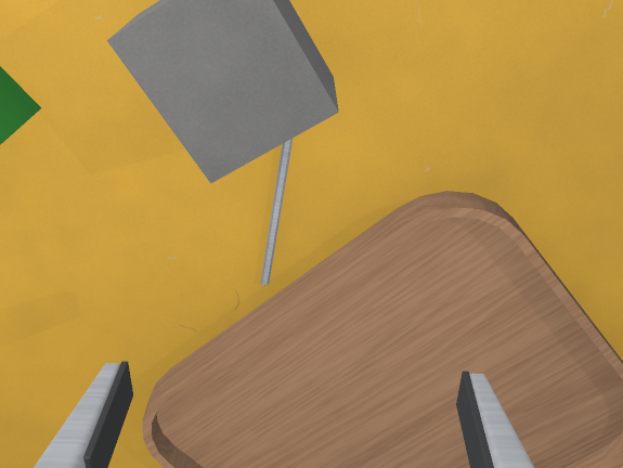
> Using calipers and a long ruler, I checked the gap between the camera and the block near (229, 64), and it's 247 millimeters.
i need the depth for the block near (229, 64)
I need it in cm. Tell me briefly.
In camera coordinates, the block near (229, 64) has a depth of 24.7 centimetres.
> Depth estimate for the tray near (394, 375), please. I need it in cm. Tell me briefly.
The distance between the lens and the tray near (394, 375) is 38.6 centimetres.
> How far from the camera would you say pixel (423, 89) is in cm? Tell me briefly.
The distance from the camera to pixel (423, 89) is 30.5 centimetres.
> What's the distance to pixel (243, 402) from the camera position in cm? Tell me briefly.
The distance between the lens and pixel (243, 402) is 39.4 centimetres.
